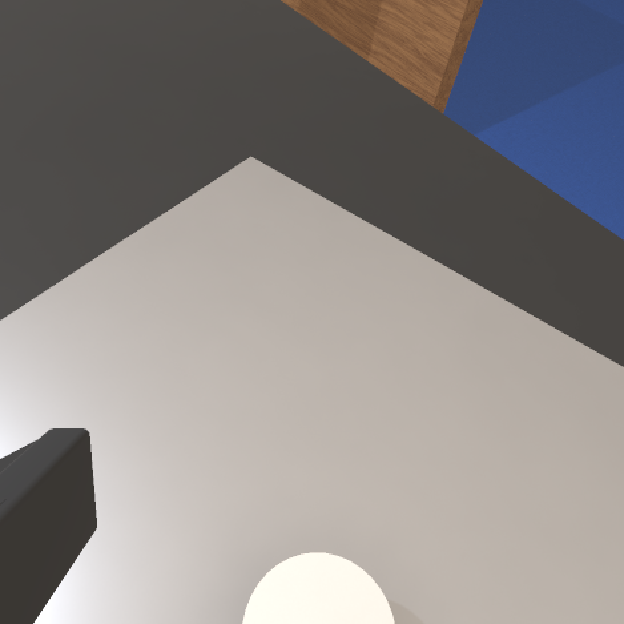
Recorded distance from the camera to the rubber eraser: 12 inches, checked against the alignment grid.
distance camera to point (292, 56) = 20.3 inches.
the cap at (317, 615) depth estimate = 8 inches.
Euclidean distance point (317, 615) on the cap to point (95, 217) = 9.9 inches.
